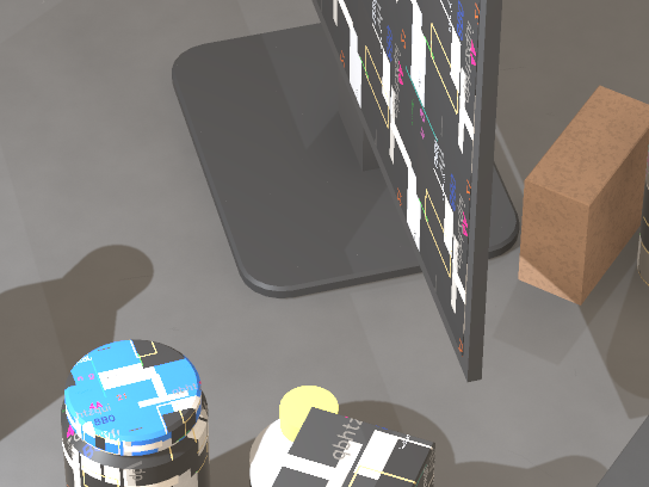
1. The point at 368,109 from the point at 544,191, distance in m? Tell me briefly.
Approximately 0.1 m.
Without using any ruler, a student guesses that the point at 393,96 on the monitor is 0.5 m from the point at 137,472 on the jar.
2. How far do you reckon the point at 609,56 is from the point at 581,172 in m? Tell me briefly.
Around 0.2 m, point to point.
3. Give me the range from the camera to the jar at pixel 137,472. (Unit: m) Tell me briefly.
About 1.7 m.
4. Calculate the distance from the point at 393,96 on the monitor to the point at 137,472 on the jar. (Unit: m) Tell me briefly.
Somewhere around 0.3 m.
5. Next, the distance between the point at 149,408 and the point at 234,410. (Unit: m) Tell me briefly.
I get 0.2 m.
